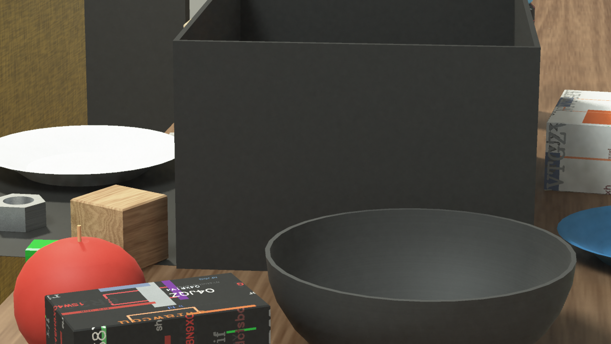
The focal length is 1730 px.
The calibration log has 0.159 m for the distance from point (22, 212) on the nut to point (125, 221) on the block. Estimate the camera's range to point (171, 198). 1.613 m.
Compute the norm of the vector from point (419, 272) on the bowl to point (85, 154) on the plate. I get 0.569 m.
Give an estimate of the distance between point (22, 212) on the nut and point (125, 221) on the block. Straight line: 0.159 m.
